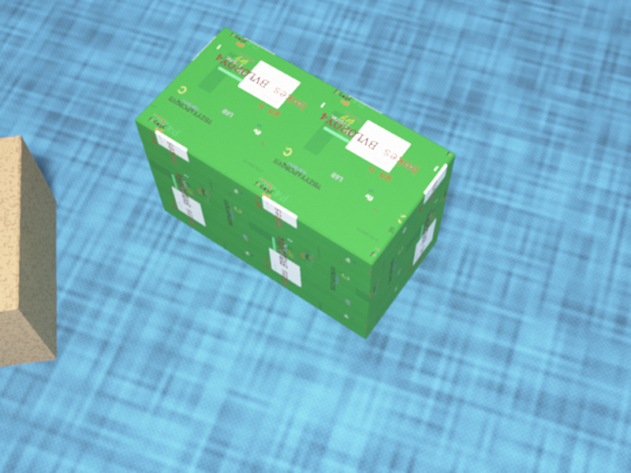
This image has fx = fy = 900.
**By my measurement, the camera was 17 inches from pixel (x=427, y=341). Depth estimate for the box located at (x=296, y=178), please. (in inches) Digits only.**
15

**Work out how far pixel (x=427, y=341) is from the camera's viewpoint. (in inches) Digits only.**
17

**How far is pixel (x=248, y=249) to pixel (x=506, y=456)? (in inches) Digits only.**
6.1

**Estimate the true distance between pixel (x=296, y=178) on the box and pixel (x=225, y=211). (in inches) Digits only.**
2

